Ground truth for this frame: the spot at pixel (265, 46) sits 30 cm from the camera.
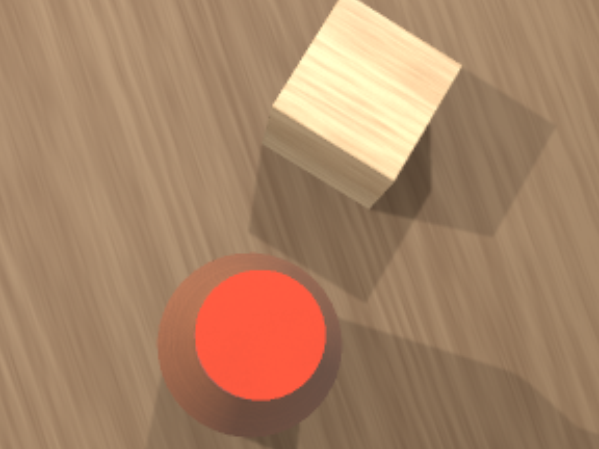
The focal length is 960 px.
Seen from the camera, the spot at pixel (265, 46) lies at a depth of 30 cm.
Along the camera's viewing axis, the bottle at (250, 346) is 17.9 cm out.
